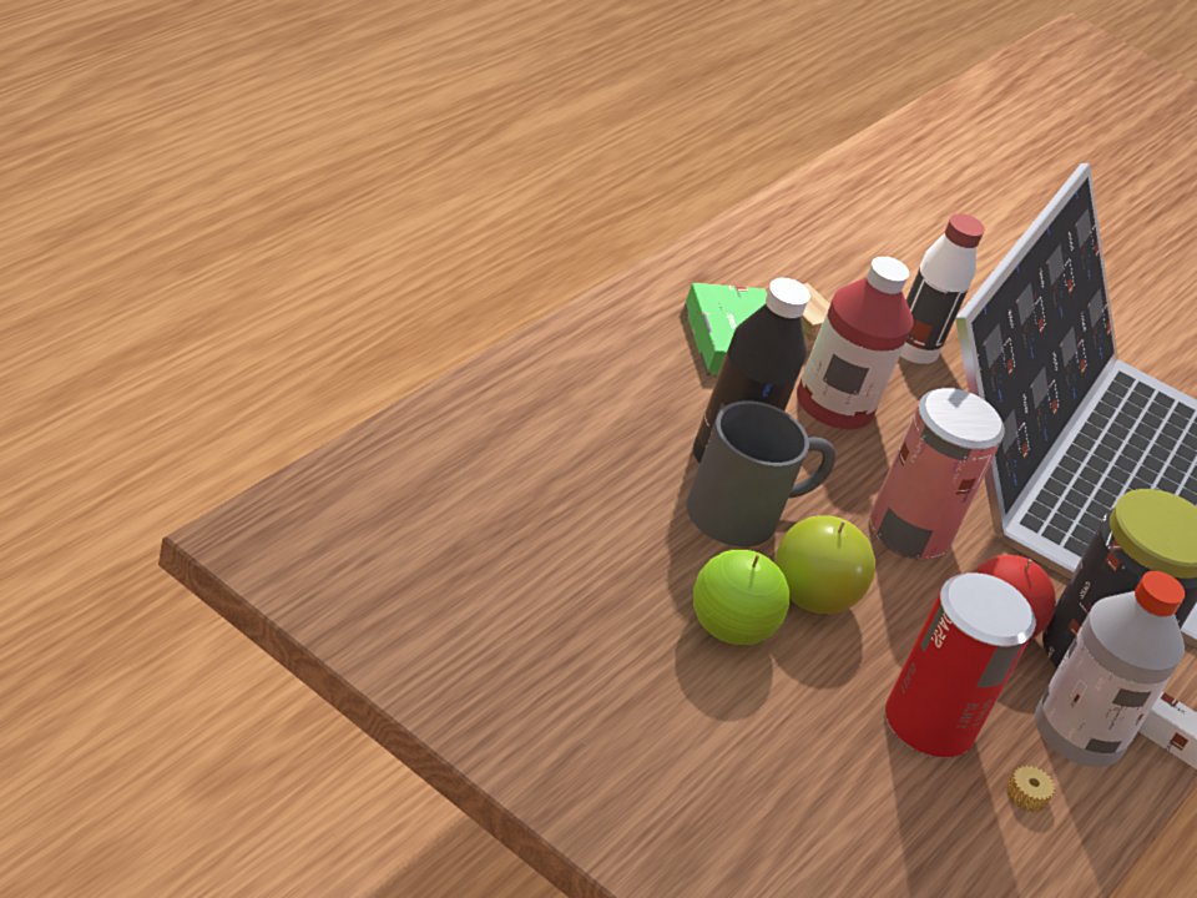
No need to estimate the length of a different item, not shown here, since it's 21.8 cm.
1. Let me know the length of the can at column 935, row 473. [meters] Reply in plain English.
0.13 meters end to end.
